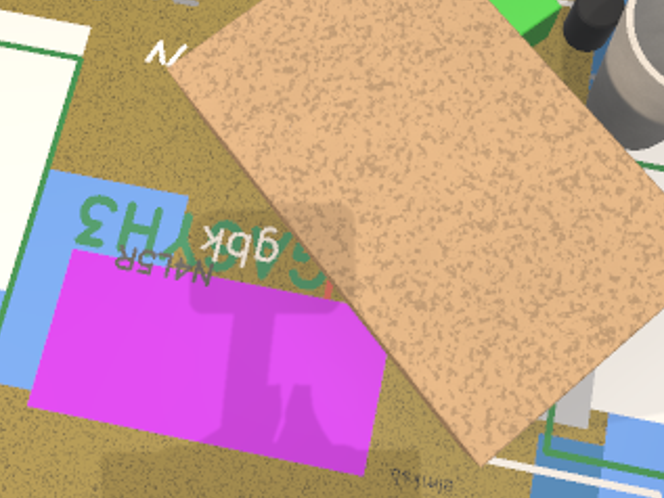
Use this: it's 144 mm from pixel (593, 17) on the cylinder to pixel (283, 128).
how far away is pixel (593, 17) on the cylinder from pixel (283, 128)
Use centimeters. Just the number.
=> 14.4
